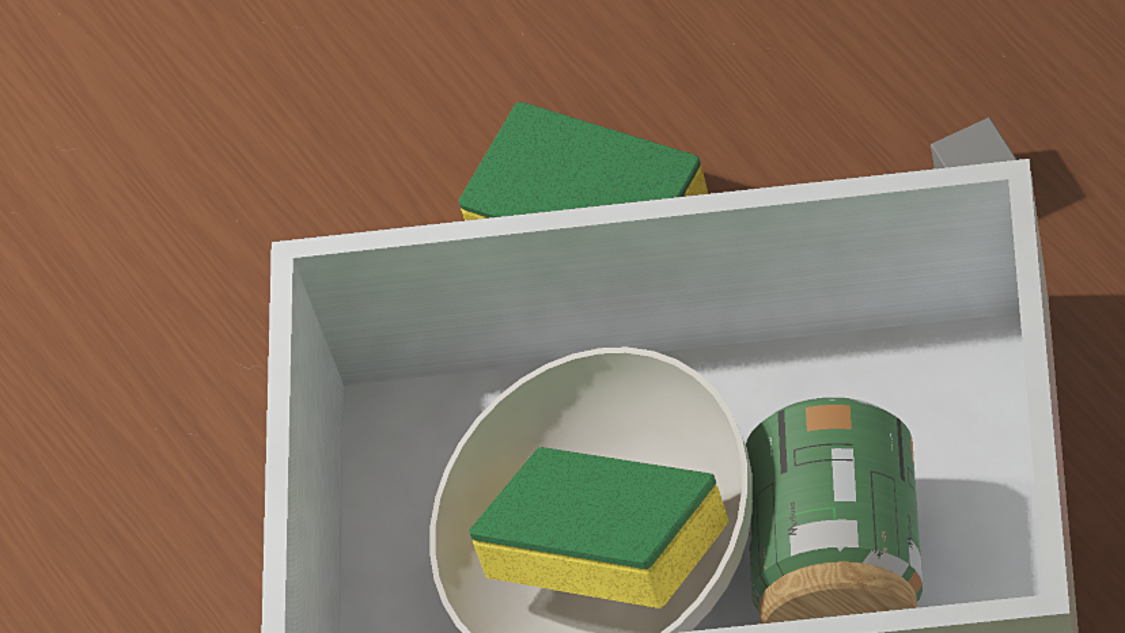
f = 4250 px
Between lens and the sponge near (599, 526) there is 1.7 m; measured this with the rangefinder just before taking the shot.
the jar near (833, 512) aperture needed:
0.07 m
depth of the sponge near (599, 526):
1.7 m
